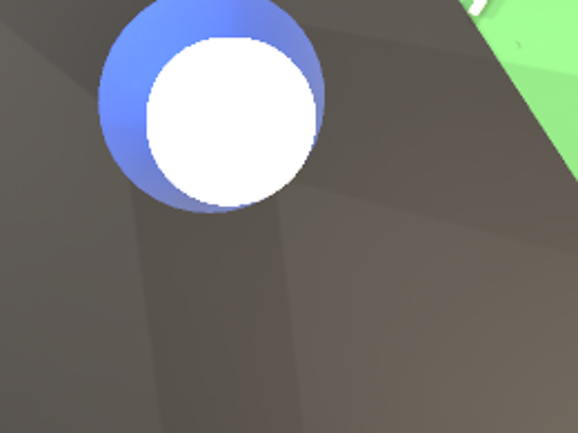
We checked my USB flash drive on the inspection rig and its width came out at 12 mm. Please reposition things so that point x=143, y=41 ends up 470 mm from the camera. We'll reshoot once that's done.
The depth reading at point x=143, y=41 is 144 mm.
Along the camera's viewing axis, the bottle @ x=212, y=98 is 120 mm out.
